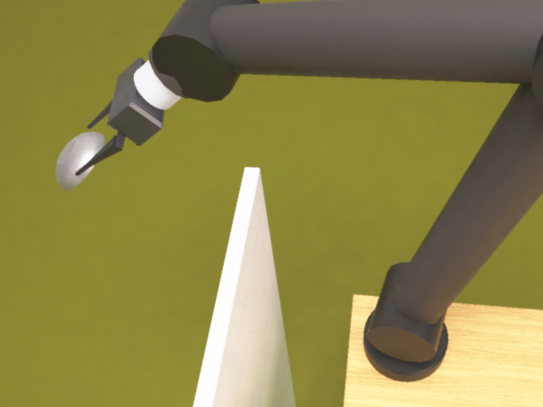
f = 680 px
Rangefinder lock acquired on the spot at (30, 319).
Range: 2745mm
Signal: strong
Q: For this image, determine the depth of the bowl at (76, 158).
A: Roughly 1242mm
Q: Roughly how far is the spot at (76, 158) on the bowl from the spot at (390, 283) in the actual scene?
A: Roughly 619mm
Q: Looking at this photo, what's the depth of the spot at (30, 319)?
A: 2745mm
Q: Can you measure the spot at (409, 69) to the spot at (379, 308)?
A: Roughly 581mm
